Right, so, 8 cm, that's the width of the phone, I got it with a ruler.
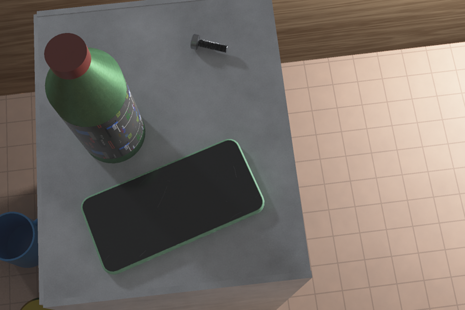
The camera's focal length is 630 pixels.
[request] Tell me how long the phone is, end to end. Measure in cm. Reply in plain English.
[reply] 16.5 centimetres end to end.
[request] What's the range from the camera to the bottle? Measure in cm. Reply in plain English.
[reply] 48.9 centimetres.
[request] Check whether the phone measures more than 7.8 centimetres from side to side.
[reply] yes
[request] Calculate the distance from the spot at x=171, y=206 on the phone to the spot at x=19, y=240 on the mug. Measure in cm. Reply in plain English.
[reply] I get 72.4 centimetres.
